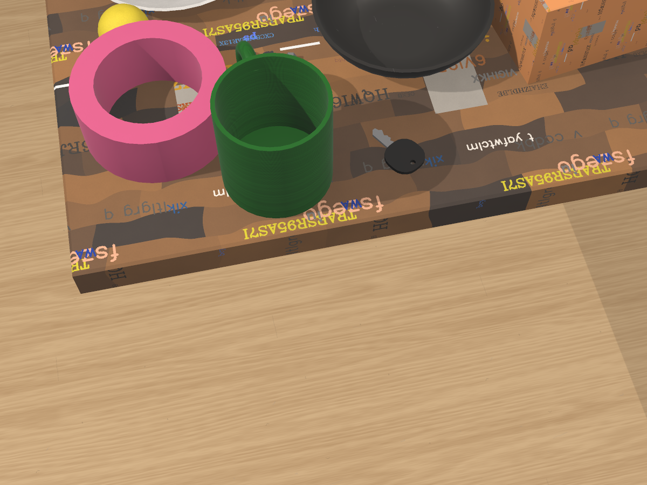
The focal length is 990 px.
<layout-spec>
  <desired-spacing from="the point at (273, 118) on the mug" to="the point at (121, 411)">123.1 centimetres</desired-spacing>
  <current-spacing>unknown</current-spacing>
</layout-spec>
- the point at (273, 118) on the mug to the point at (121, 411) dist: 97.3 centimetres
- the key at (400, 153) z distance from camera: 71.5 centimetres
